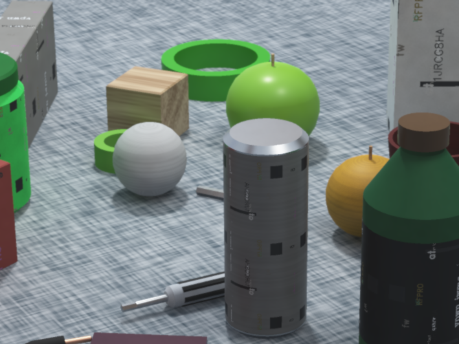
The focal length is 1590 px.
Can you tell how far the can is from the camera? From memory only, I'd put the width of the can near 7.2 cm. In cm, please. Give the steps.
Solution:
True size ≈ 5.2 cm
Opposite edges: (224, 228), (307, 228)
Apparent size = 307 - 224 = 83 px
Distance = focal length × true size / apparent size = 1590 × 5.2 / 83 = 99.6 cm
